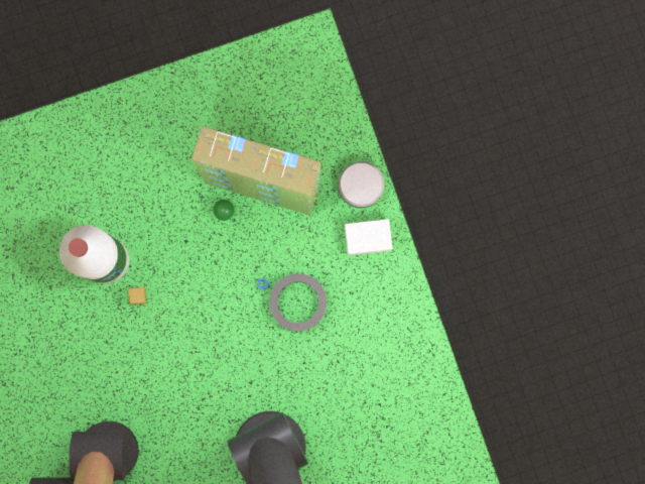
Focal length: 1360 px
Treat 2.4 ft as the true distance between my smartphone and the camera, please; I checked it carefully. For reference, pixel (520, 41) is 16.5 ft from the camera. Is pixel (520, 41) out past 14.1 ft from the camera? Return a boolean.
true

